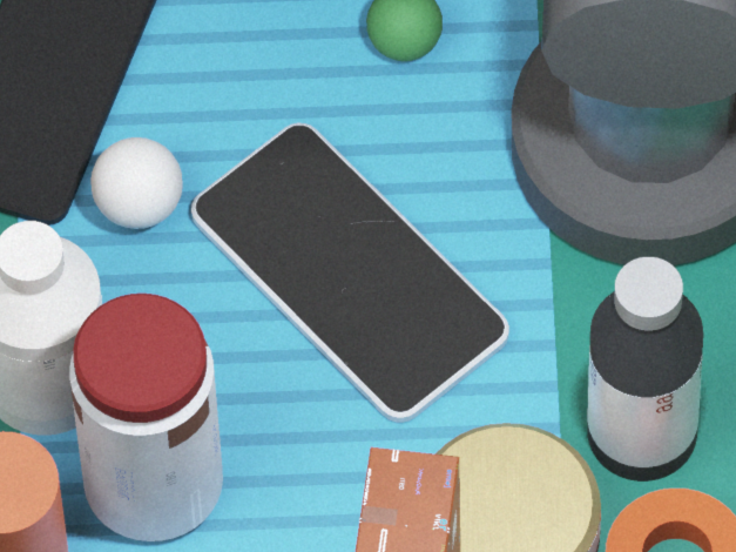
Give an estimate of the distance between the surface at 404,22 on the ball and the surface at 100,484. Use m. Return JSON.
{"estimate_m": 0.28}
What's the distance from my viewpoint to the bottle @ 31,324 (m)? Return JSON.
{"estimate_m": 2.9}
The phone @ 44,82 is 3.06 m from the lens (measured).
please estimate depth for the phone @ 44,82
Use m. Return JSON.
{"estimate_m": 3.06}
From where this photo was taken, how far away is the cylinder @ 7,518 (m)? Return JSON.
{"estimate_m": 2.88}
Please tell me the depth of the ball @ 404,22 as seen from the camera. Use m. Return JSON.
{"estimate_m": 3.04}
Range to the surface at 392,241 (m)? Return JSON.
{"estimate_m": 3.02}
